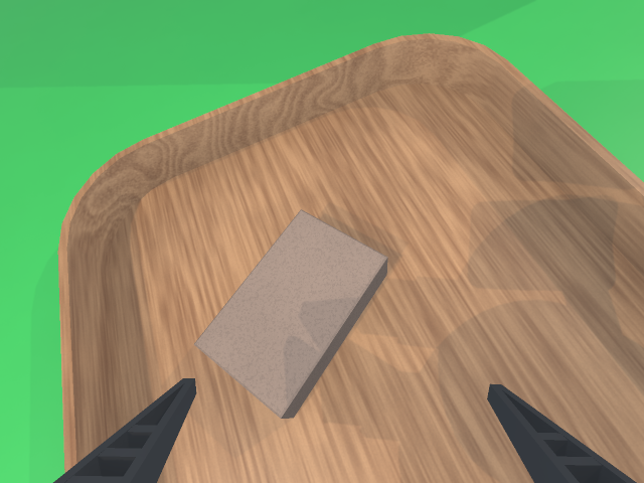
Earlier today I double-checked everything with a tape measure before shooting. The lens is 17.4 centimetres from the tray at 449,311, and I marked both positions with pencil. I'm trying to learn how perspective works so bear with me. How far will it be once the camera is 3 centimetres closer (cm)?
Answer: 14.4 centimetres
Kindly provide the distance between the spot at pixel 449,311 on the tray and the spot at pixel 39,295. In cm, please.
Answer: 24.6 centimetres
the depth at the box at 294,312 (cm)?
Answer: 15.9 centimetres
